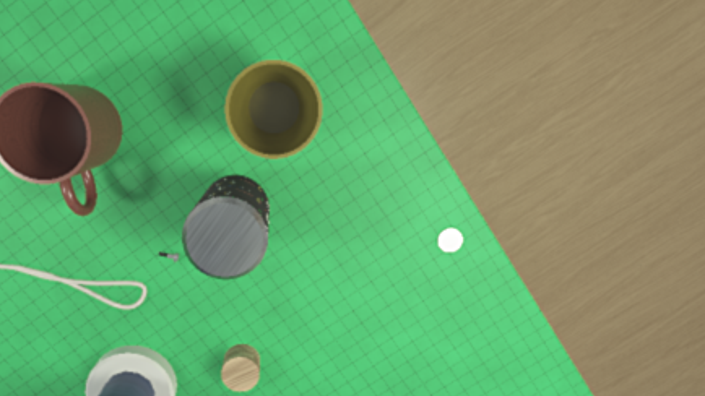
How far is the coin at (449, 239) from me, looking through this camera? Somewhere near 21.2 inches.
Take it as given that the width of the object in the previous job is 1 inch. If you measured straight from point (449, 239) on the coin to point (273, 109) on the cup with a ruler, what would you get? About 8.6 inches apart.
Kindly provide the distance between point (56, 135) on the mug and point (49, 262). About 5 inches apart.
